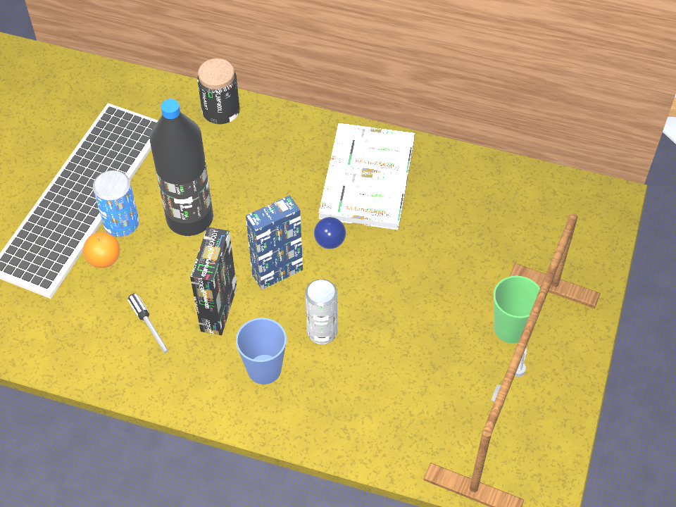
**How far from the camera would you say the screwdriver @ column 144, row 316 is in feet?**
roughly 6.8 feet

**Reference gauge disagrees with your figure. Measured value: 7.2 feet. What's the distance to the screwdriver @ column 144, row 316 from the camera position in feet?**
7.2 feet

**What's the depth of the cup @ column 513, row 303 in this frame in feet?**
roughly 7.1 feet

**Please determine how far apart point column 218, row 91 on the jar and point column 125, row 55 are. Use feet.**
roughly 1.8 feet

